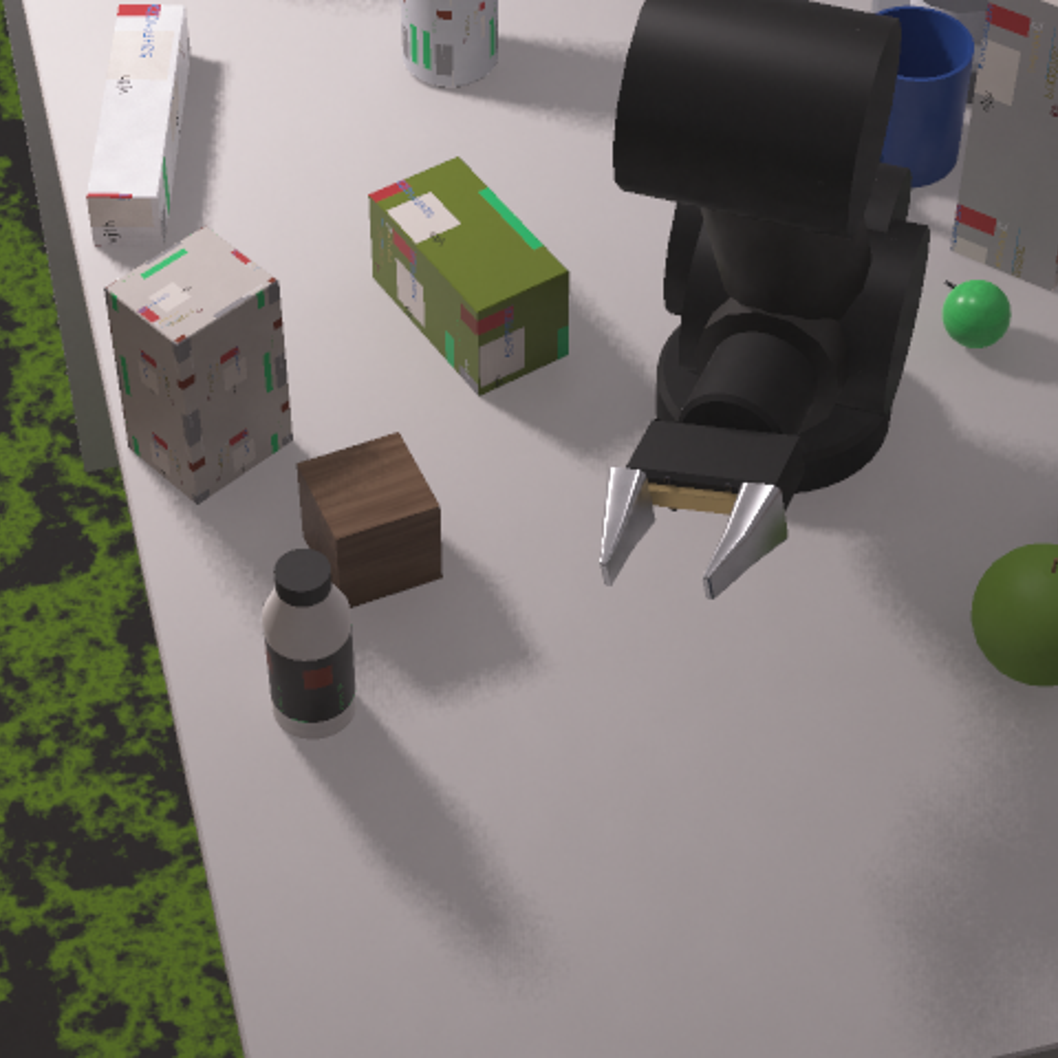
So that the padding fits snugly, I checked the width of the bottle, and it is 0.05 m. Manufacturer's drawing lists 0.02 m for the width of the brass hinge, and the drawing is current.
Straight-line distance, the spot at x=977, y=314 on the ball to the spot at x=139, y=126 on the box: 0.6 m.
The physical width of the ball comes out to 0.04 m.
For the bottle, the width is 0.05 m.
